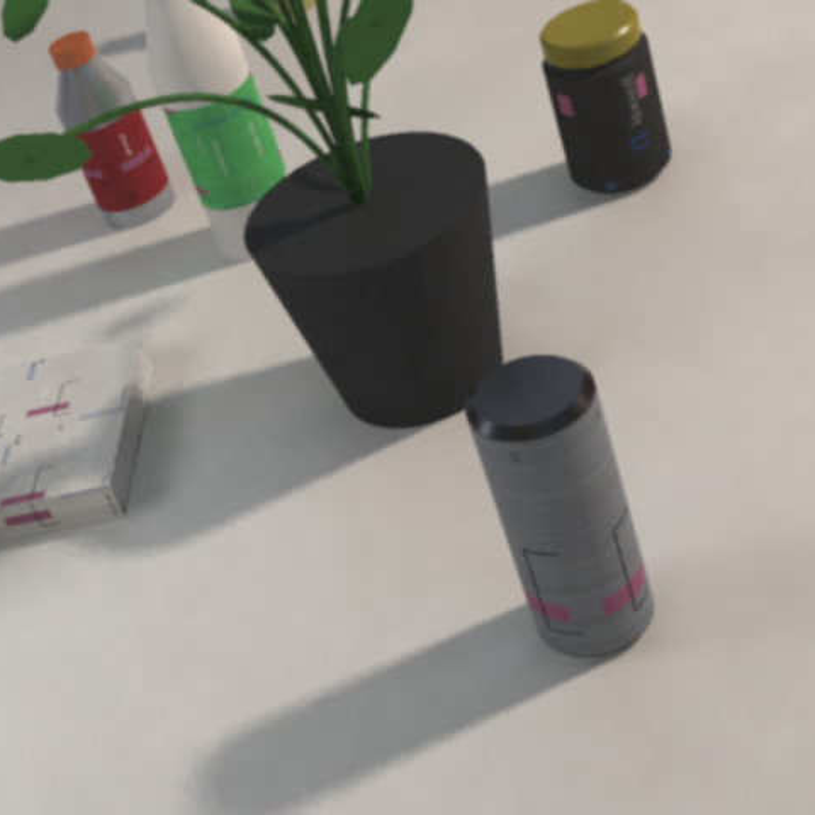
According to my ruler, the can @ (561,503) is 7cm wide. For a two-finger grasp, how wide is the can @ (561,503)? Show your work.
Real size ≈ 7.0 cm (from the question)
There's nothing to calculate: the width is 7.0 cm.
